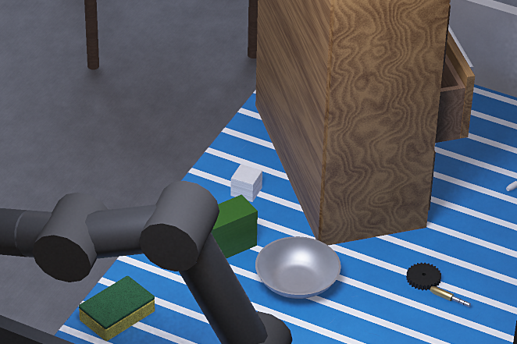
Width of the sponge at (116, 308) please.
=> 0.2 ft.
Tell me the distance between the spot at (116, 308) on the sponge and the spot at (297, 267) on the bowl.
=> 1 ft.
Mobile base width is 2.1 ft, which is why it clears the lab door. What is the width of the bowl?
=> 0.4 ft.
